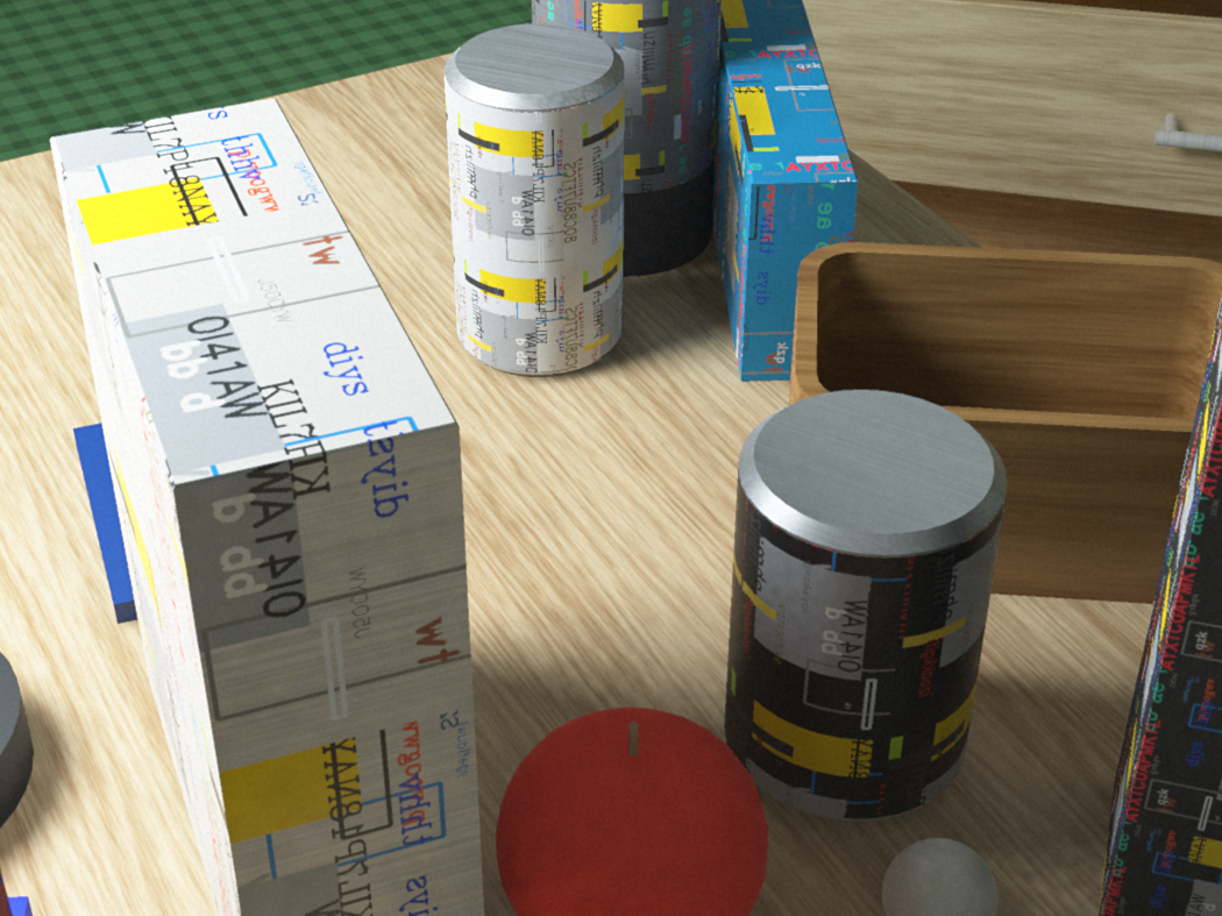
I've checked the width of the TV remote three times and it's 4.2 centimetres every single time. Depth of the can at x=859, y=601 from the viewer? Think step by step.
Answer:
True span ≈ 7.2 cm
Edge pixels: (730, 596), (987, 614)
Apparent span = sqrt((987 - 730)^2 + (614 - 596)^2) = 258 px
Focal length ≈ 2000 px
Depth = focal length * true span / apparent span = 2000 * 7.2 / 258 = 55.8 cm
